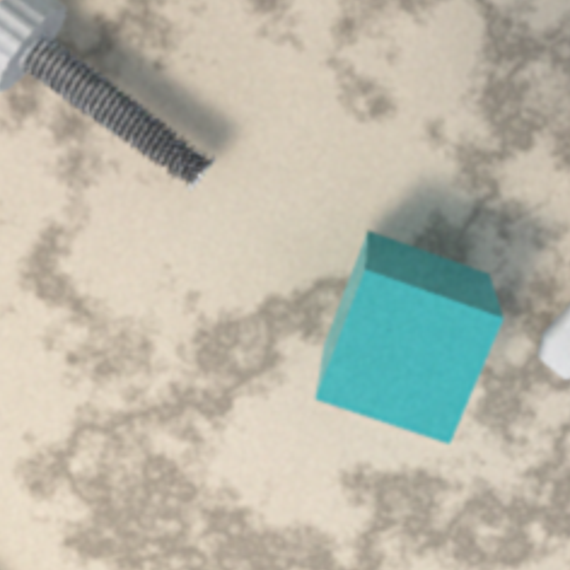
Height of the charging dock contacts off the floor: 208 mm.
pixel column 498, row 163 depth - 288 mm
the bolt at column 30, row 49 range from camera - 271 mm
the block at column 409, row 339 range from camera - 266 mm
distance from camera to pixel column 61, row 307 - 315 mm
